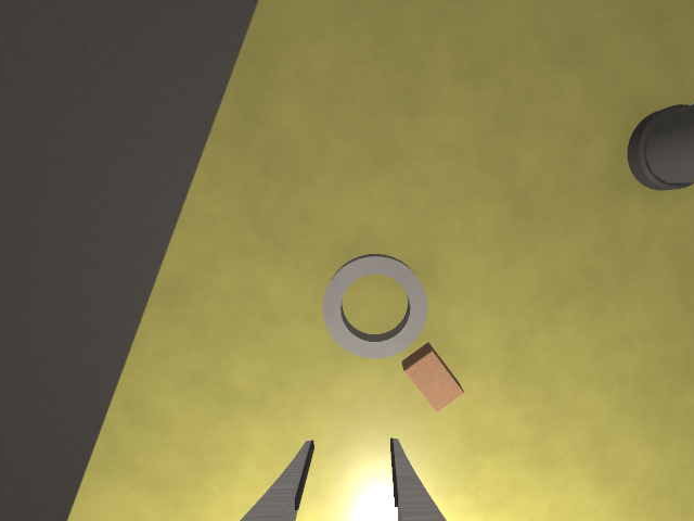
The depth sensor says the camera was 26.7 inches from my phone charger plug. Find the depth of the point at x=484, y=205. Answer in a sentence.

The depth is 14.8 inches.

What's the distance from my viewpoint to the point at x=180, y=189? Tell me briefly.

Close to 52.2 inches.

